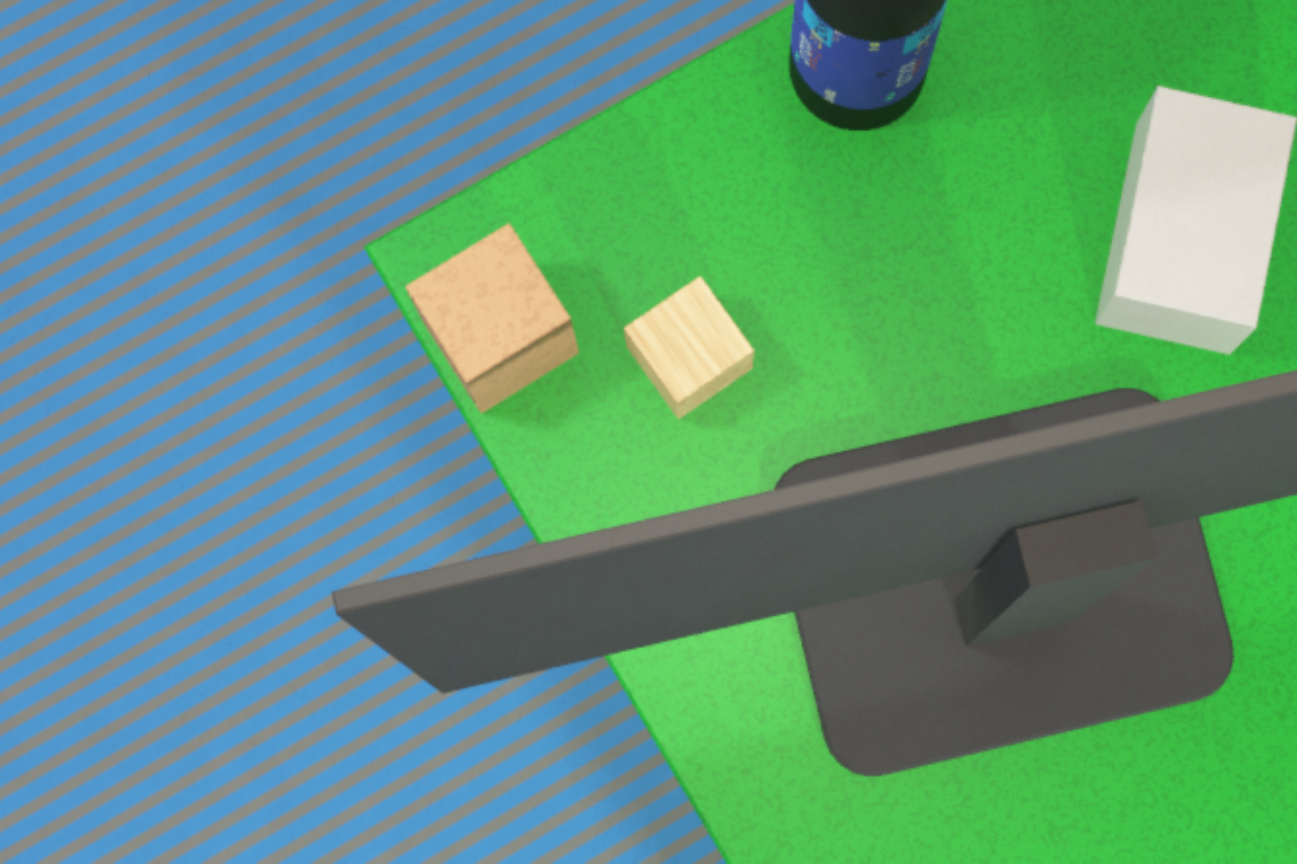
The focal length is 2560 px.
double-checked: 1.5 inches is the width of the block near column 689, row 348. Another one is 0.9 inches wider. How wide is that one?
2.4 inches.
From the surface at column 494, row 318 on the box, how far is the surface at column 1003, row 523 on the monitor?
9.9 inches.
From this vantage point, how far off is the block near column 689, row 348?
38.4 inches.
